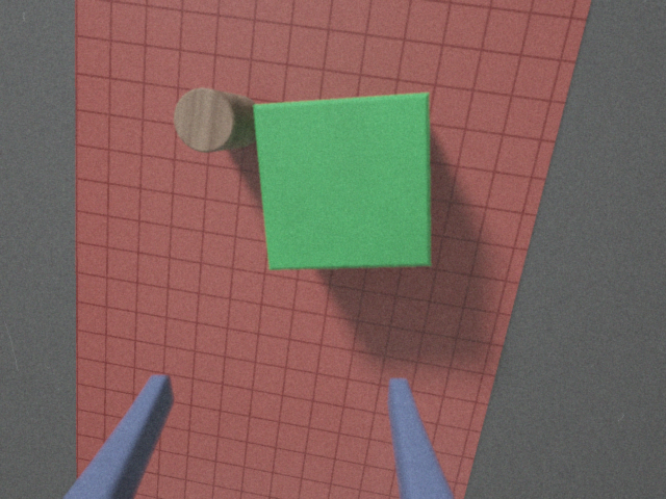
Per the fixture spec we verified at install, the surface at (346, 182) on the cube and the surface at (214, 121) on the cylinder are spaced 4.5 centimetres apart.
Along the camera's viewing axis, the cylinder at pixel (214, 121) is 14.4 centimetres out.
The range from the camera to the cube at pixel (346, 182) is 13.3 centimetres.
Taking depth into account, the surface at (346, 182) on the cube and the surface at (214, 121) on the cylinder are 4.5 centimetres apart.
